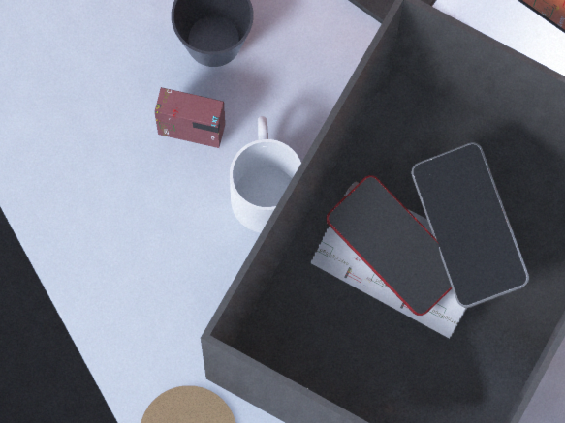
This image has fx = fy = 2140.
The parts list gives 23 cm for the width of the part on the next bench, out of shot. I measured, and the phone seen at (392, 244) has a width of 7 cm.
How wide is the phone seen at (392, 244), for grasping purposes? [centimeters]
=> 7 cm.
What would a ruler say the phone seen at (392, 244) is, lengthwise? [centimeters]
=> Approximately 15 cm.
